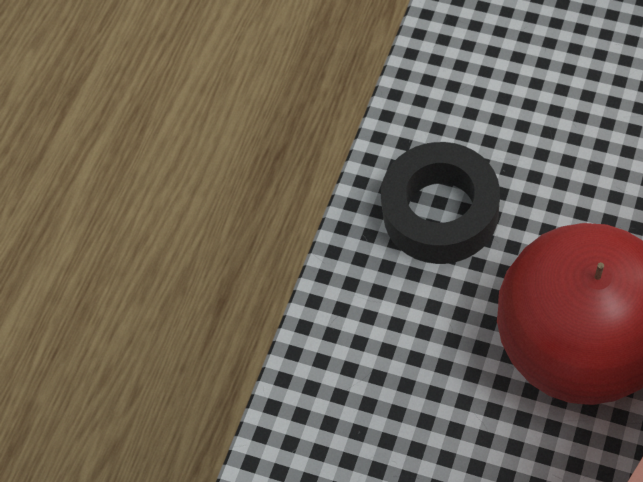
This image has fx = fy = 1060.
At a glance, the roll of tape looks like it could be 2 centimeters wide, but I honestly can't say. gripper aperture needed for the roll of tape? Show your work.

Depth: about 48.7 cm
Endpoints: (381, 202), (499, 202)
Apparent size = 499 - 381 = 118 px
Actual size = depth * apparent size / focal length = 48.7 * 118 / 1060 = 5.4 cm
